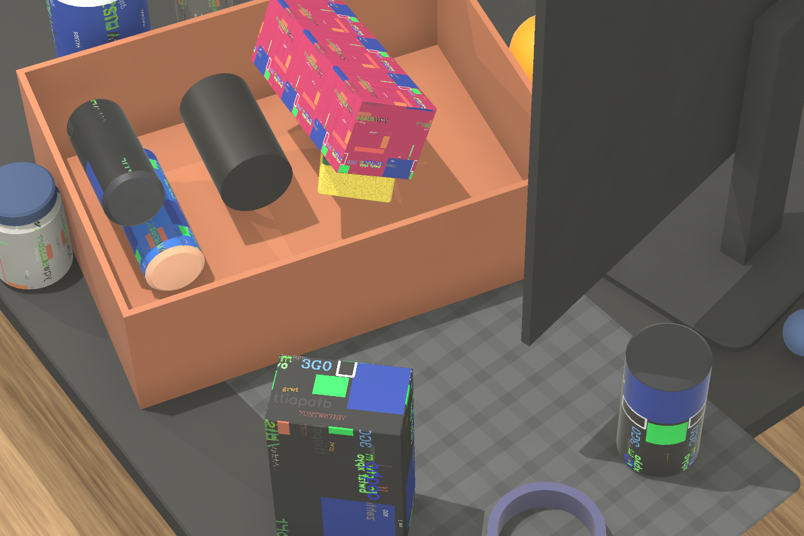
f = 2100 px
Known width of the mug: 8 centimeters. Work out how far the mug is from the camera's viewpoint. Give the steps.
Real span: about 8.0 cm (from the question)
Edges: (201, 158), (269, 125)
Span in pixels = sqrt((269 - 201)^2 + (158 - 125)^2) = 76 px
Distance = focal length * real span / span in pixels = 2100 * 8.0 / 76 = 221.1 cm
